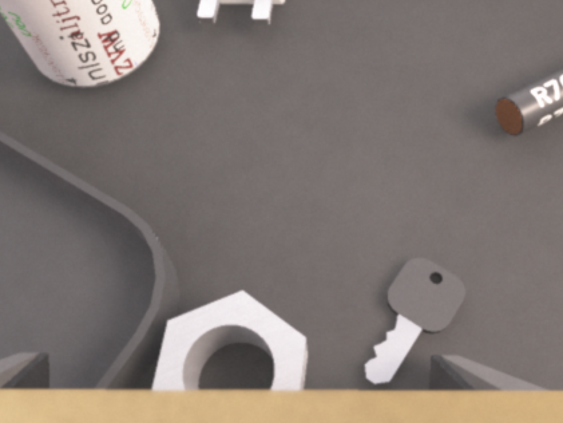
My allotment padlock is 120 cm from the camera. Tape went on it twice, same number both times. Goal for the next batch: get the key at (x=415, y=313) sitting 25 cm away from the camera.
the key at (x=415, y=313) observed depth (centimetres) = 16
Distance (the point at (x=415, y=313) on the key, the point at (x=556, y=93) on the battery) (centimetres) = 9
